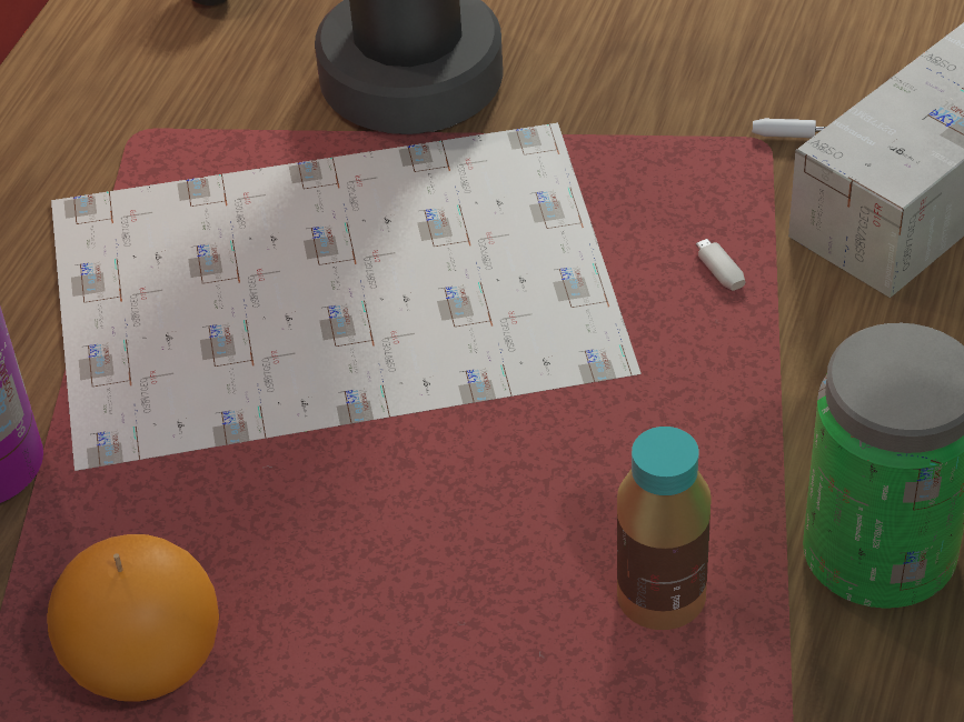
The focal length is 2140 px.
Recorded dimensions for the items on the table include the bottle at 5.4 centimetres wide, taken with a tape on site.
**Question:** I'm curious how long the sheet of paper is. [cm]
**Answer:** 38.5 centimetres.

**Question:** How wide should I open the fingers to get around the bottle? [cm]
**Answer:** 5.4 centimetres.

